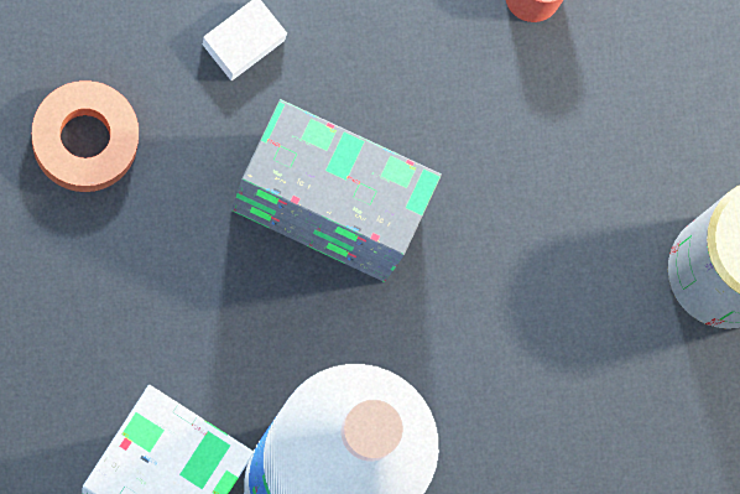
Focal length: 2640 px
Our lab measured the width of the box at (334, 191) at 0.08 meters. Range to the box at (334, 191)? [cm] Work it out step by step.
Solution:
Physical size = 8.0 cm, as given
Edge pixels: (254, 154), (415, 229)
Size in pixels = √((415 - 254)² + (229 - 154)²) = 178 px
Depth = focal length · physical size / size in pixels = 2640 · 8.0 / 178 = 118.7 cm
